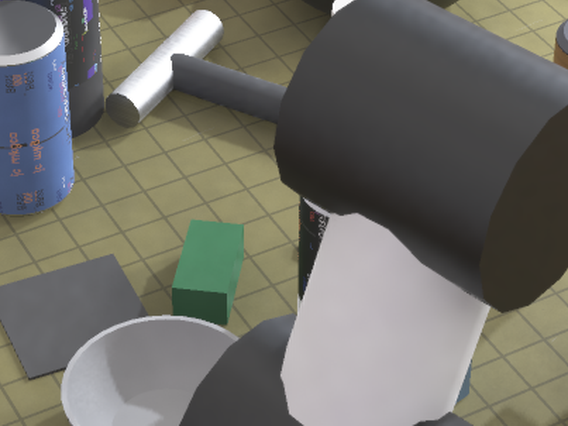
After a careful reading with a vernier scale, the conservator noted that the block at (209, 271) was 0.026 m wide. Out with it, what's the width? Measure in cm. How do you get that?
Physical size = 2.6 cm (your figure)
Answer: 2.6 cm
